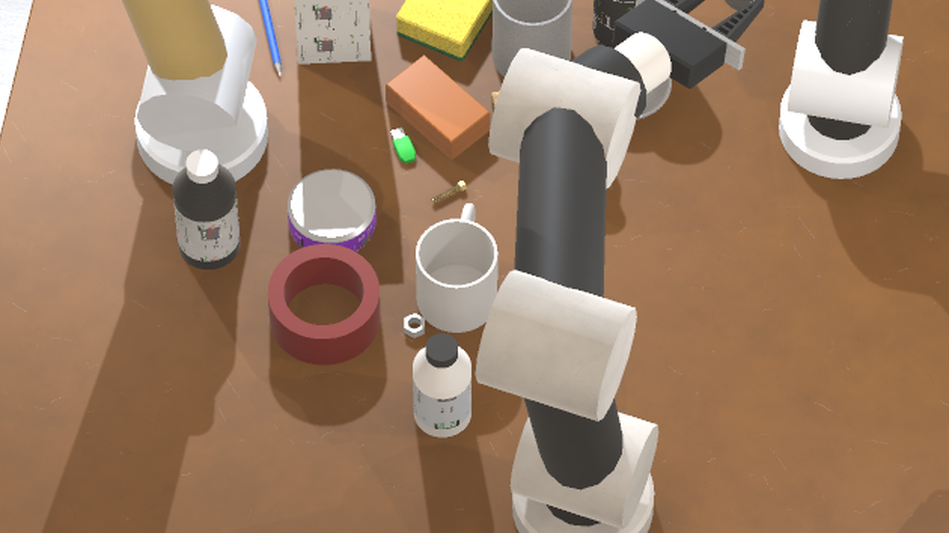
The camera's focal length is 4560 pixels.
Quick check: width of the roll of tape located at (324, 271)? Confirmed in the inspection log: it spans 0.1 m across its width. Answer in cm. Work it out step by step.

Physical size ~ 10.0 cm, as given
There's nothing to calculate: the width is 10.0 cm.
